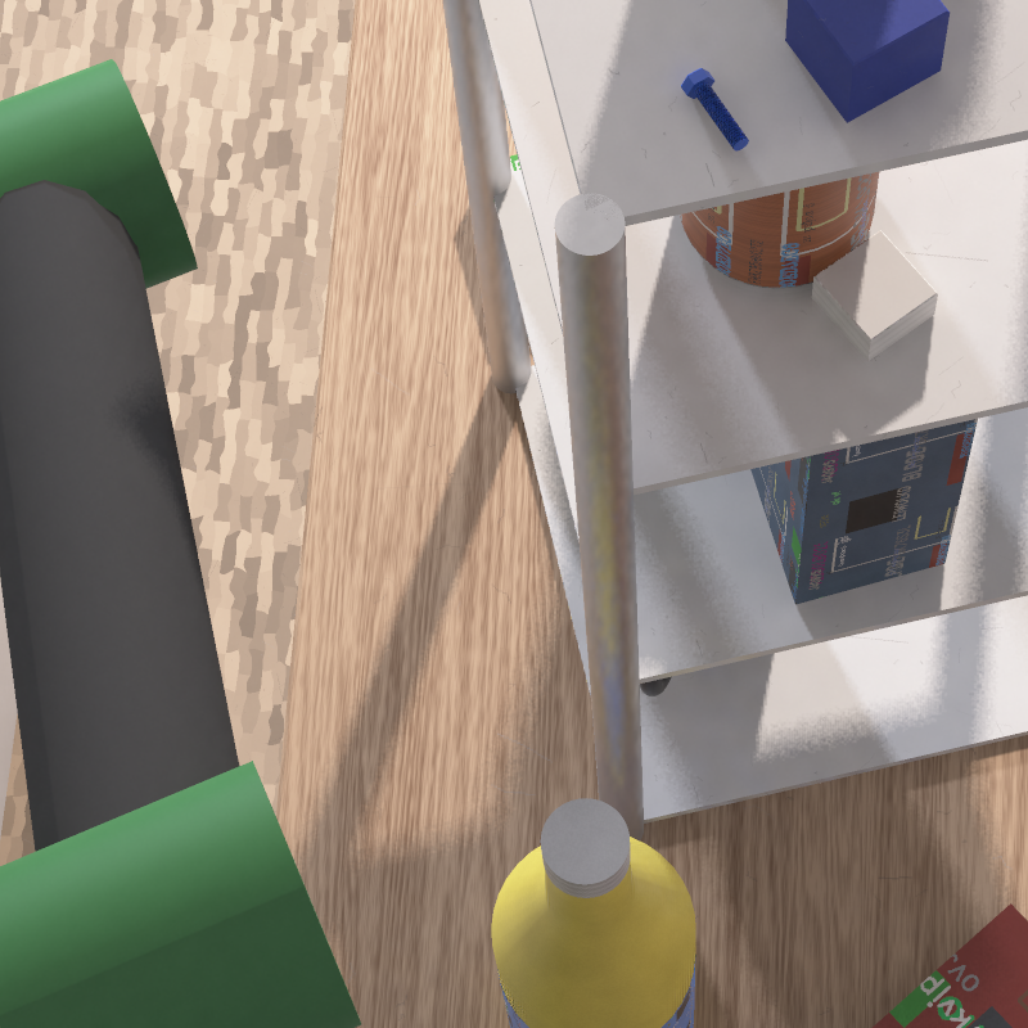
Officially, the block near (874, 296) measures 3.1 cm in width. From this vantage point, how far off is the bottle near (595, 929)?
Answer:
103.5 cm.
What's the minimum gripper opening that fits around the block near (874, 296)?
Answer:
3.1 cm.
